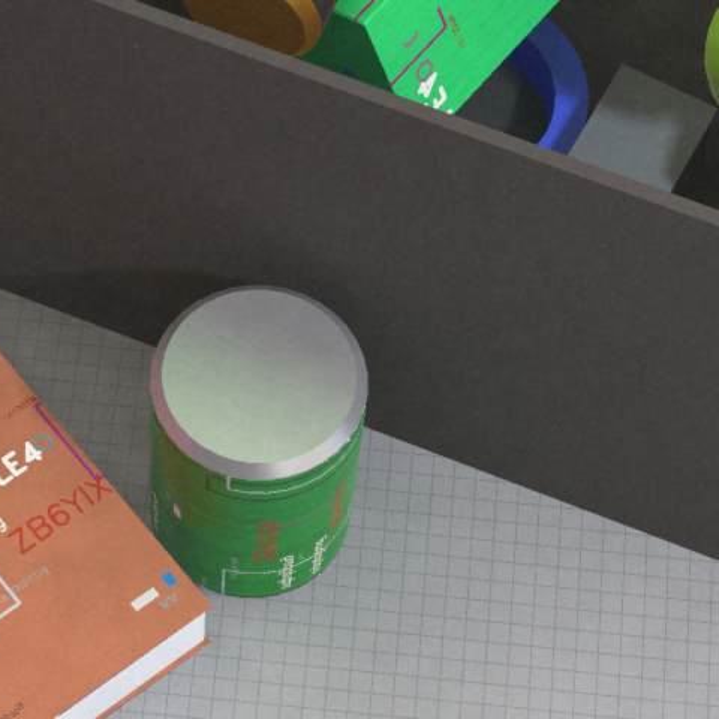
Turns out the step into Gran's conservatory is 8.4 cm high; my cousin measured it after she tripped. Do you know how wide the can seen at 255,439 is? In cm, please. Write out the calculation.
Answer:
Depth ≈ 102.1 cm
Endpoints: (150, 441), (360, 441)
Span in pixels = 360 - 150 = 210 px
Focal length ≈ 2990 px
Real span = depth · span in pixels / focal length = 102.1 · 210 / 2990 = 7.2 cm
